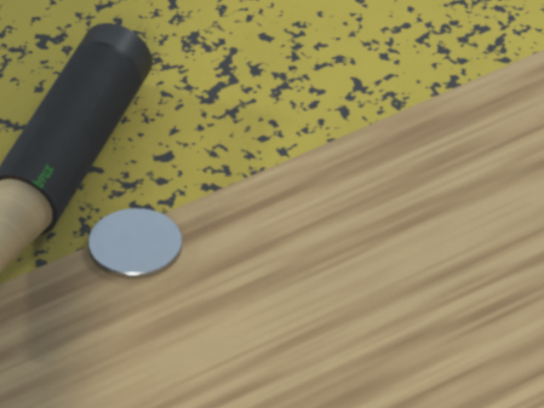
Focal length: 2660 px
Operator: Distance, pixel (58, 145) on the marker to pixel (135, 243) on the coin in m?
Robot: 0.029 meters
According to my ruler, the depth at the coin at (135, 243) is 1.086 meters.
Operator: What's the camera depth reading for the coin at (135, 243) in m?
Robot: 1.086 meters
